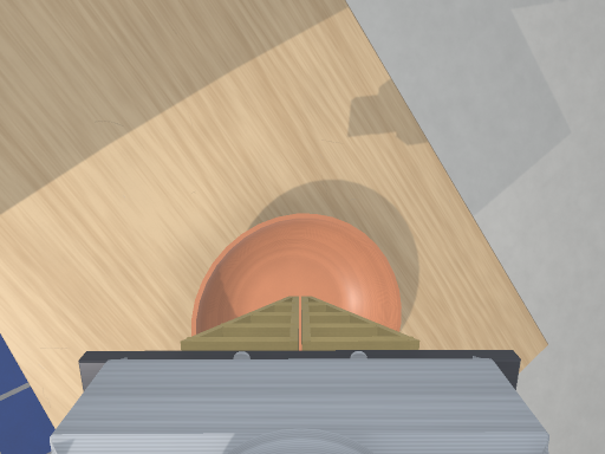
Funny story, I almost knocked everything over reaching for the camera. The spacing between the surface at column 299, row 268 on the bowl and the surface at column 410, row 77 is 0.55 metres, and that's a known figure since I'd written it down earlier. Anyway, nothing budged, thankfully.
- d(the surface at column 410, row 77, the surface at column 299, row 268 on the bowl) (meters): 0.55
